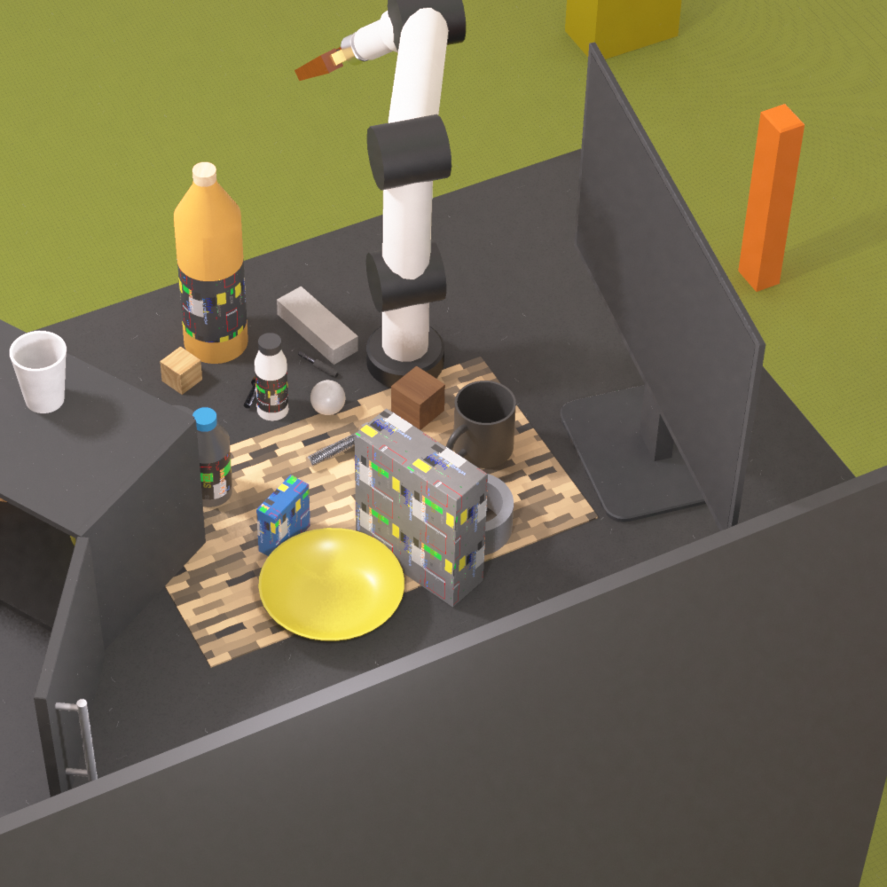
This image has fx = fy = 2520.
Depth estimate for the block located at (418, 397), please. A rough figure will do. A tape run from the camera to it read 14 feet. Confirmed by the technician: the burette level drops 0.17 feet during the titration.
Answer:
14 feet
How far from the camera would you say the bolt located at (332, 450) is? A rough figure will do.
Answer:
About 14 feet
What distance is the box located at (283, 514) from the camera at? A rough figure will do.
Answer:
About 13 feet
